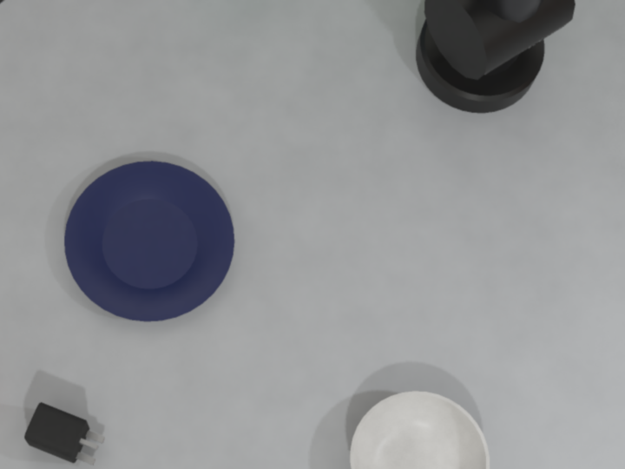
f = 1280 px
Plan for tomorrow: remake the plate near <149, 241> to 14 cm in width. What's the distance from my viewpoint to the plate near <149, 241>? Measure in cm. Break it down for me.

True size ≈ 16.4 cm
Edges: (64, 241), (233, 241)
Size in the image = 233 − 64 = 169 px
Depth = focal length × true size / size in the image = 1280 × 16.4 / 169 = 124.2 cm
